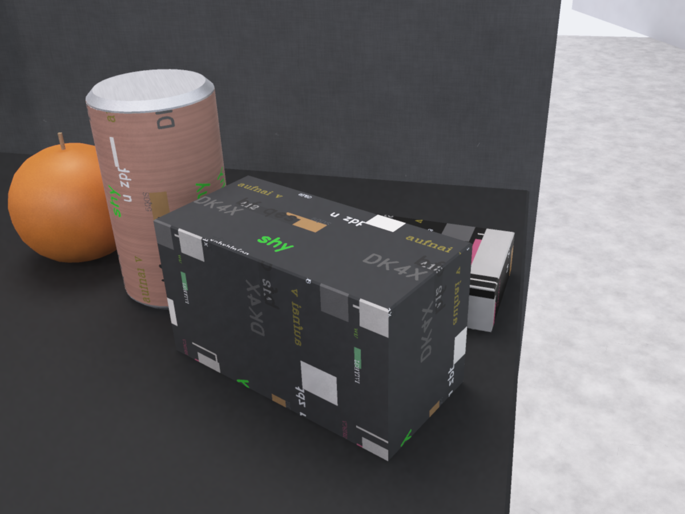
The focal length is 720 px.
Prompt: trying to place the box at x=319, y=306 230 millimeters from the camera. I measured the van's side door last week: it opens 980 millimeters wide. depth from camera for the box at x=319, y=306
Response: About 289 millimeters.

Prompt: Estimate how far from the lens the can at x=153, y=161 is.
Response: About 362 millimeters.

